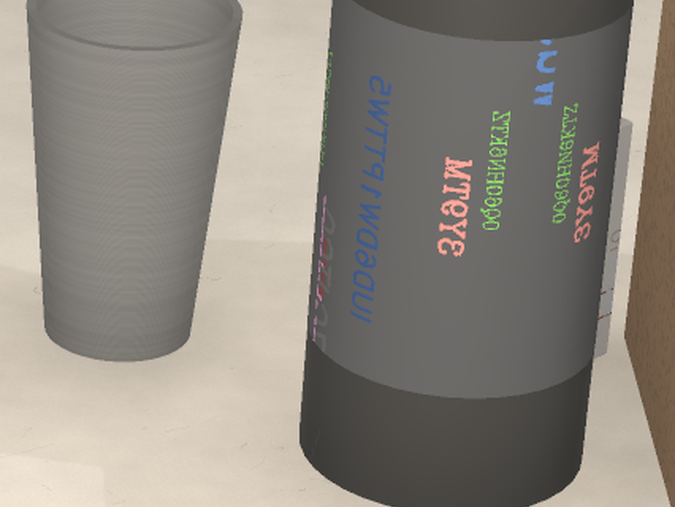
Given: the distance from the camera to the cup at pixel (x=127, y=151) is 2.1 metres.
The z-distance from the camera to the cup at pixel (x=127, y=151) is 2.1 metres.
